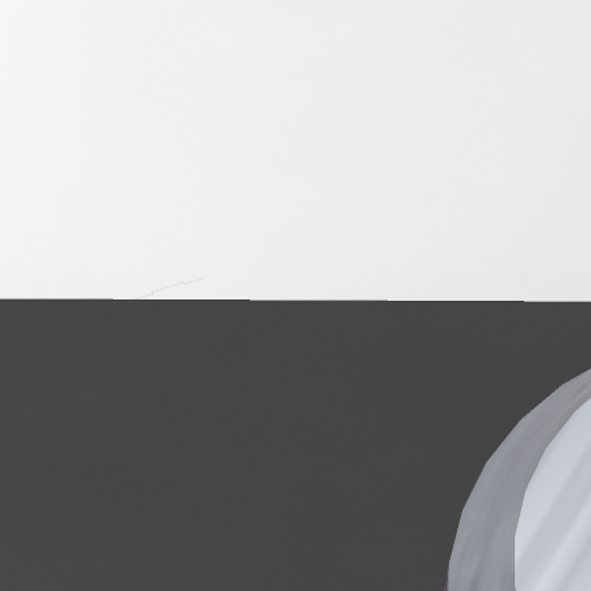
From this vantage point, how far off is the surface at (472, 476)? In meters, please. 0.327 m.
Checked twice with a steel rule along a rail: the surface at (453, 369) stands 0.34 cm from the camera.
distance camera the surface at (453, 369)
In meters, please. About 0.34 m, going by the photo. Is 0.34 cm a typo?
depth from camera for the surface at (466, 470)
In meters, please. 0.328 m.
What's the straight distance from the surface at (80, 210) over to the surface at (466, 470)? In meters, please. 0.077 m.
